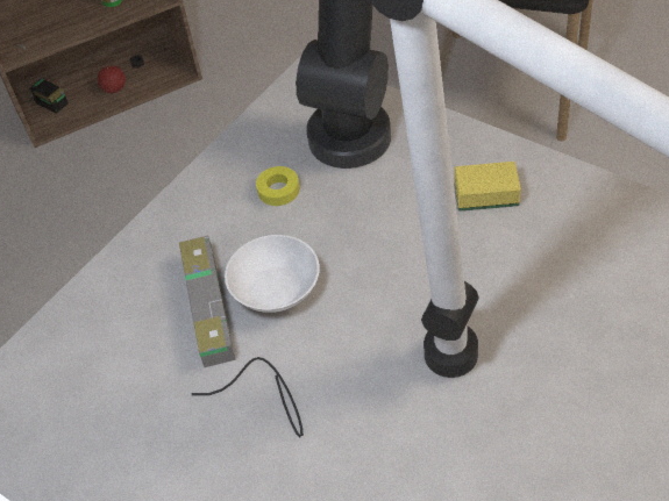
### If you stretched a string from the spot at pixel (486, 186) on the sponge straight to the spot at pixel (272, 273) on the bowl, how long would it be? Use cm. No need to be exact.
33 cm

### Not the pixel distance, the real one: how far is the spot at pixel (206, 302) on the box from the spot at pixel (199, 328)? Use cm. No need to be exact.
4 cm

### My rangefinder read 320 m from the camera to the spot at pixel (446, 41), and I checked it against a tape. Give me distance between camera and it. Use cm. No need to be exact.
Roughly 316 cm. The 320 m figure must have the wrong number or unit.

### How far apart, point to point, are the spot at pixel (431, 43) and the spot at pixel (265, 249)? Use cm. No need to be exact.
57 cm

